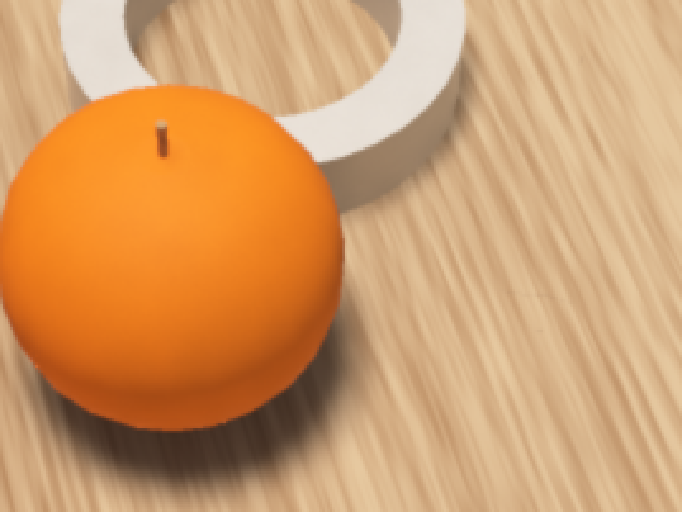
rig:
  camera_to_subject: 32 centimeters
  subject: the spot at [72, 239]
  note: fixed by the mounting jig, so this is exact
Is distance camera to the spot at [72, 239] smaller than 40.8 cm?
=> Yep.
